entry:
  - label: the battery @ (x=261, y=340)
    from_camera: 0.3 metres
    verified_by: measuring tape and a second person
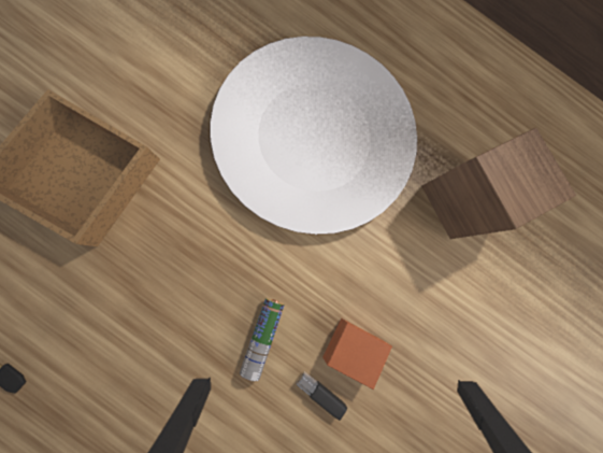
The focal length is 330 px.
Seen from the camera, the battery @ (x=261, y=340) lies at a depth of 0.3 metres.
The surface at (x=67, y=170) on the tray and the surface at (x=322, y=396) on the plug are 0.32 metres apart.
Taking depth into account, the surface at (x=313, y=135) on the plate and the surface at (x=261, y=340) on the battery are 0.21 metres apart.
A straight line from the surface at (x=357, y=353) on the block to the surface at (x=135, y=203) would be 0.25 metres long.
